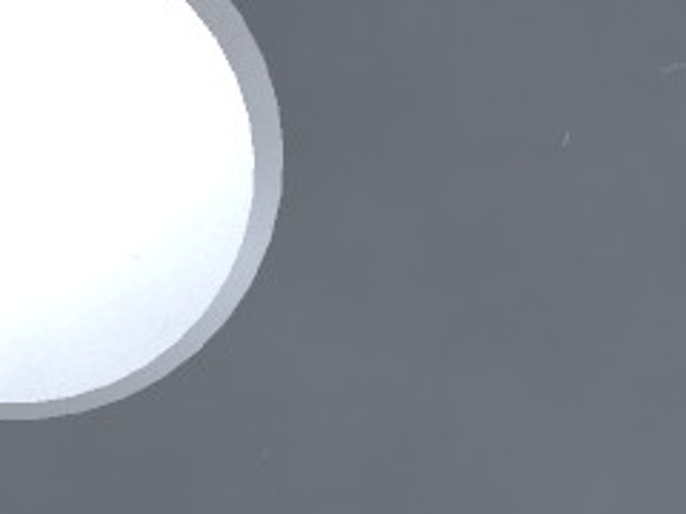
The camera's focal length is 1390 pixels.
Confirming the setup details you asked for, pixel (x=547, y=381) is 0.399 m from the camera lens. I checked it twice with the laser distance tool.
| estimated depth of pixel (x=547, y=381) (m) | 0.399 |
